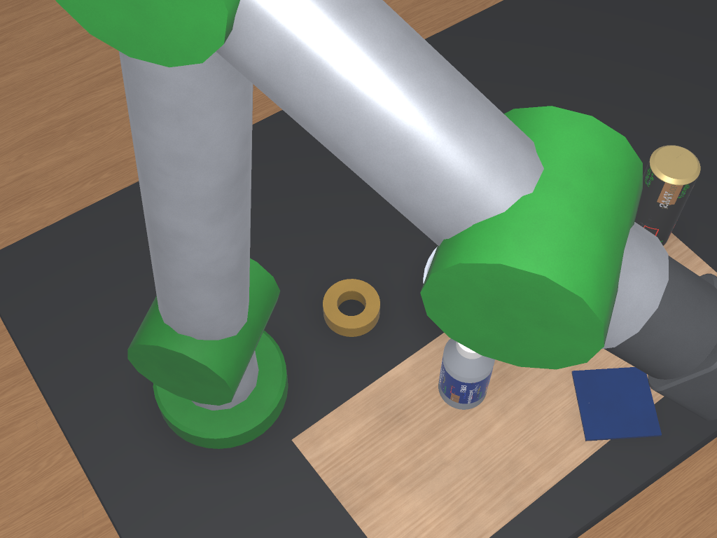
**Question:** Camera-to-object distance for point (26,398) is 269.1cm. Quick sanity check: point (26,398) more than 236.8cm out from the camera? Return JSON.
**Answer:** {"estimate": true}

